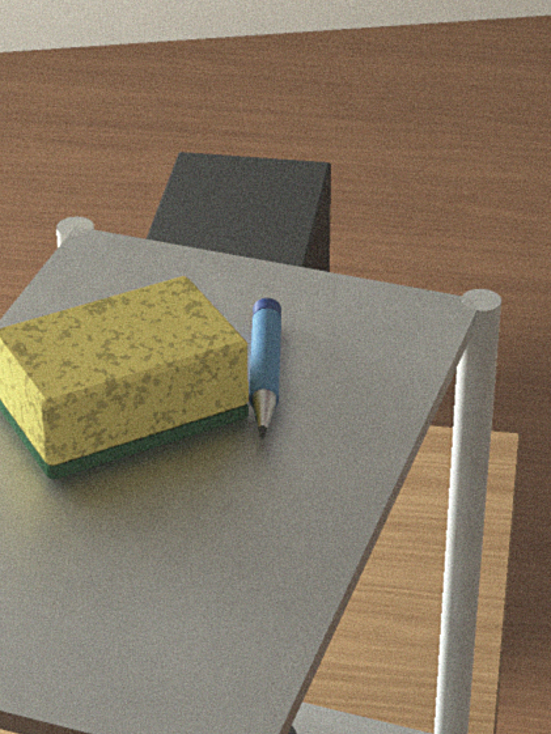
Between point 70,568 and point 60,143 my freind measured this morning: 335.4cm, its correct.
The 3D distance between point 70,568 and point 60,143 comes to 335.4cm.
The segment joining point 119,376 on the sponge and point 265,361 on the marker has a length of 7.5cm.
